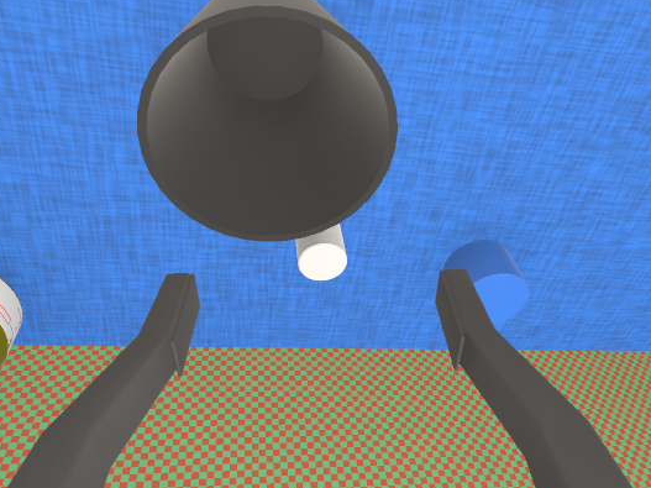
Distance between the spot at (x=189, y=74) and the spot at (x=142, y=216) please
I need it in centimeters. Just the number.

11.5

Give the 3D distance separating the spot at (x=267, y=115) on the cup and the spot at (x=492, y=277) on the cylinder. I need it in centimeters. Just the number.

16.6

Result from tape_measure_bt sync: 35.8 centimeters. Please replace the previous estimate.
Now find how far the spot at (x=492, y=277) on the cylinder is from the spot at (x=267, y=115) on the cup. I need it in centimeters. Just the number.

35.8

